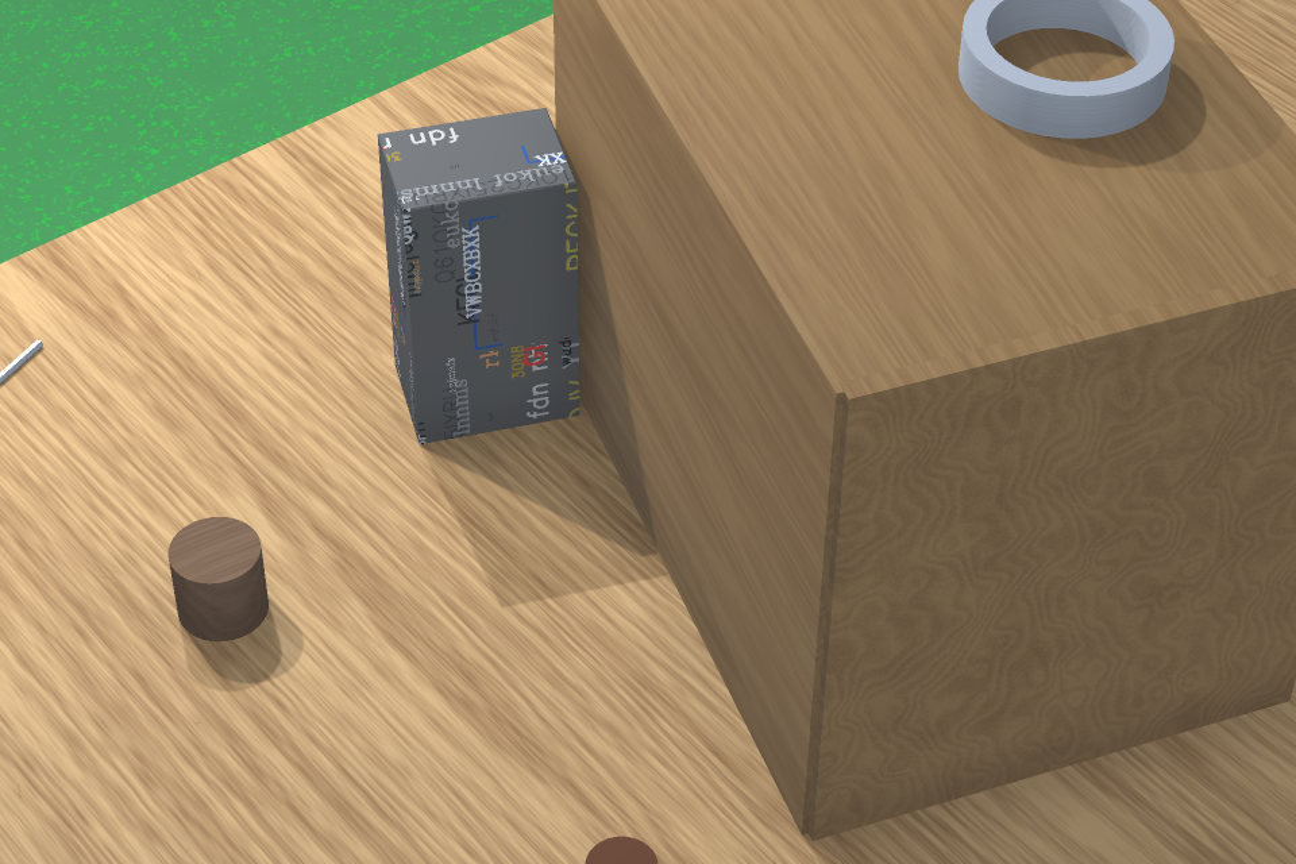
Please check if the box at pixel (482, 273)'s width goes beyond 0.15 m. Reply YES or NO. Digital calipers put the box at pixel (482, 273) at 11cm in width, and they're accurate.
NO.
